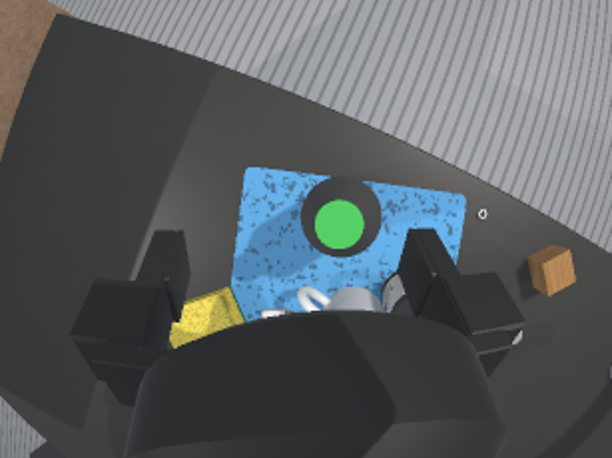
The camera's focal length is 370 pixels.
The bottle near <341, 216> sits 22.3 centimeters from the camera.
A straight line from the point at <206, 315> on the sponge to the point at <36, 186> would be 35.2 centimeters long.
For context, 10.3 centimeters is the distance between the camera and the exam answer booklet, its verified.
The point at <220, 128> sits 41.6 centimeters from the camera.
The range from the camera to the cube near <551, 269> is 35 centimeters.
